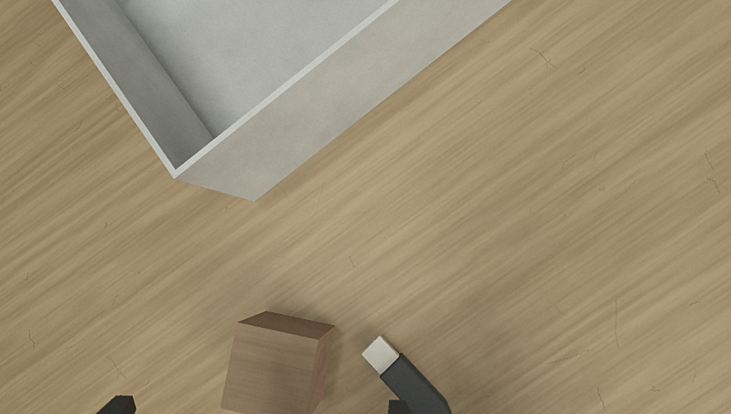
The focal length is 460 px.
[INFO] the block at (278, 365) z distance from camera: 8.7 inches
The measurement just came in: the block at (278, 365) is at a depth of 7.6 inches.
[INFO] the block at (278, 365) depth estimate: 7.6 inches
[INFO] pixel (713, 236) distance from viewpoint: 8.2 inches
